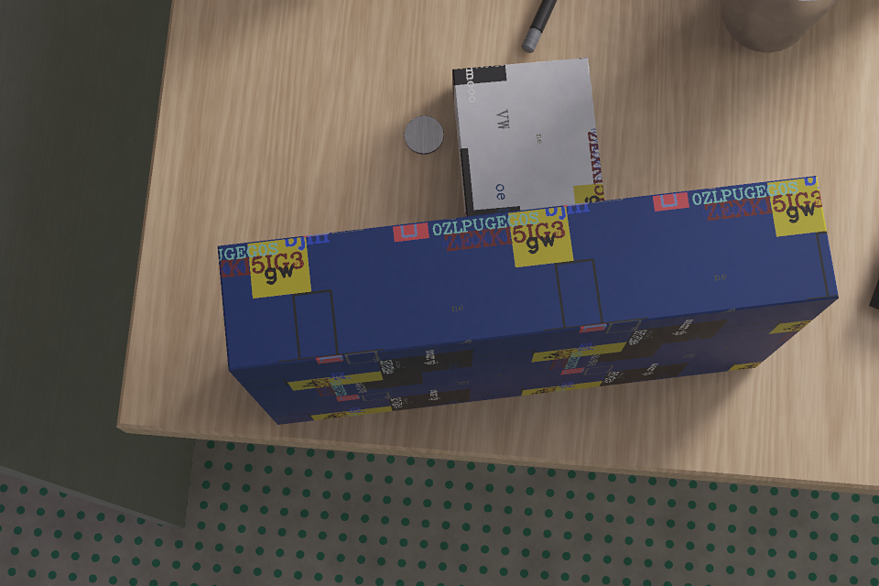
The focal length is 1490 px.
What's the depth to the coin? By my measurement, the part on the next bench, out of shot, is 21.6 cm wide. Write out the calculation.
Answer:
Physical size ≈ 2.1 cm
Edge pixels: (410, 121), (437, 147)
Size in the image = sqrt((437 - 410)^2 + (147 - 121)^2) = 37 px
Depth = focal length * physical size / size in the image = 1490 * 2.1 / 37 = 84.6 cm
